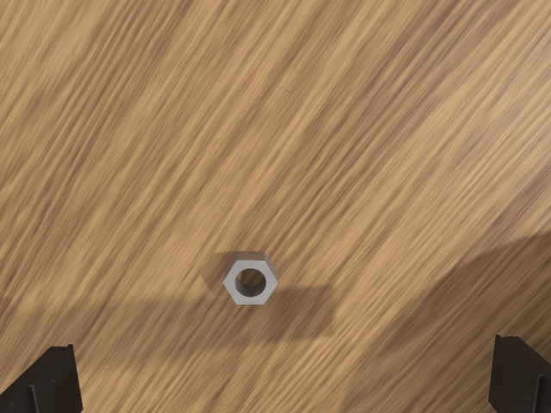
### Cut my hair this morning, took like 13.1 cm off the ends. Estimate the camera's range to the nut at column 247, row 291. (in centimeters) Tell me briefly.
About 12.3 cm.

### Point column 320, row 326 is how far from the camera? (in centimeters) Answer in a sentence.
I'd estimate 13.3 cm.

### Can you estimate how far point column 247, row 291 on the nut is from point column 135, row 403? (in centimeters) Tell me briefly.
About 6.7 cm, straight-line.

